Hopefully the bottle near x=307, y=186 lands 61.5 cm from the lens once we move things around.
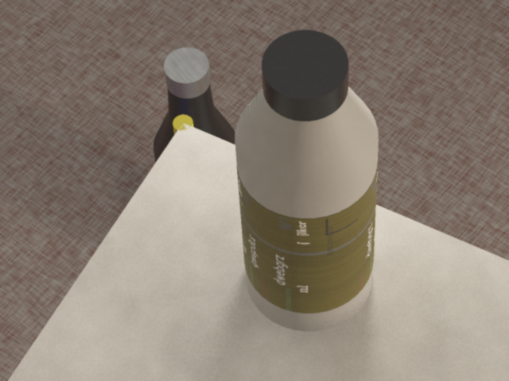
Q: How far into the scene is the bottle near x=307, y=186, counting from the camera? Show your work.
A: Actual span ≈ 5.1 cm
Opposite edges: (238, 180), (376, 180)
Span in pixels = 376 − 238 = 138 px
Focal length ≈ 1750 px
Depth = focal length × actual span / span in pixels = 1750 × 5.1 / 138 = 64.7 cm
